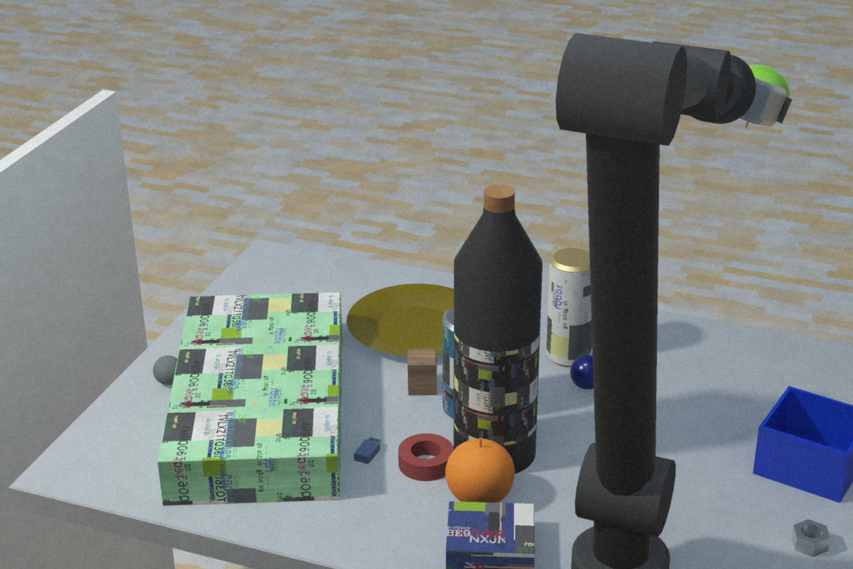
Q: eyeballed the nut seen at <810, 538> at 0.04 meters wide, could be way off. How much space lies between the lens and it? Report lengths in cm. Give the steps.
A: Real size ≈ 3.6 cm
Endpoints: (791, 534), (829, 541)
Apparent size = √((829 - 791)² + (541 - 534)²) = 39 px
Focal length ≈ 1450 px
Distance from the camera = focal length · real size / apparent size = 1450 · 3.6 / 39 = 133.8 cm
